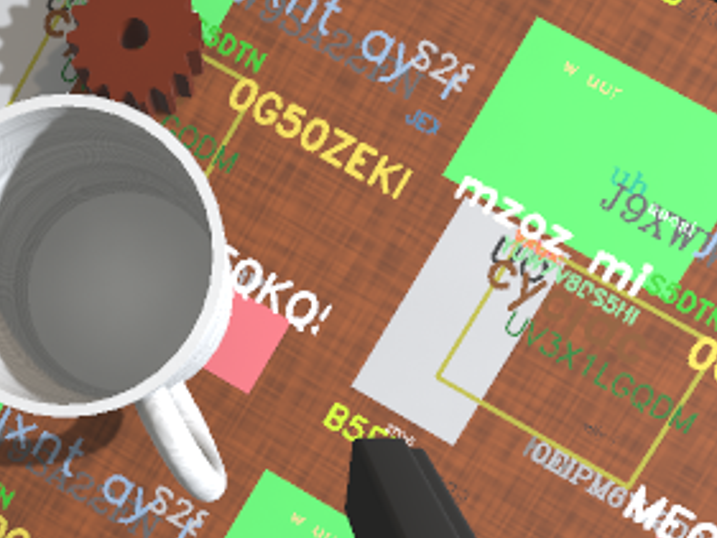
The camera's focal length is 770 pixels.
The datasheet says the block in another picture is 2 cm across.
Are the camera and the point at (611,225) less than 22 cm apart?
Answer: no
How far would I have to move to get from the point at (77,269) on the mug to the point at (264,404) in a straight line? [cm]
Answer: 9 cm
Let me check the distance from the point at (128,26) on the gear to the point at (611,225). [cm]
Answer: 19 cm
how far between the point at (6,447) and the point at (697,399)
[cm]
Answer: 25 cm
